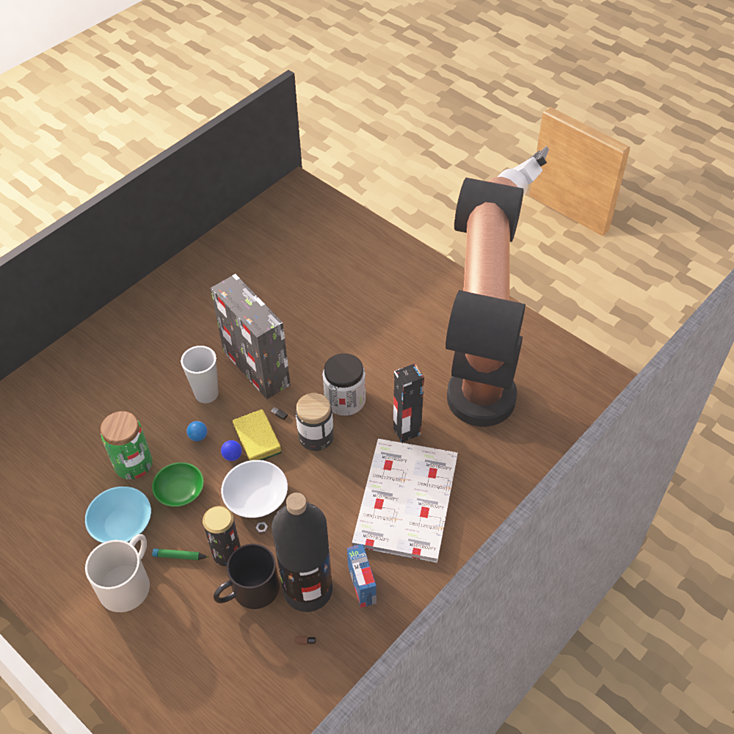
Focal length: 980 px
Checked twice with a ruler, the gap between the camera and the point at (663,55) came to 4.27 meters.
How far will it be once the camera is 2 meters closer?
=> 2.27 meters
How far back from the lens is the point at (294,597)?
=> 1.9 meters
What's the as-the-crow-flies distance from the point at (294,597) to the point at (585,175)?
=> 2.14 meters
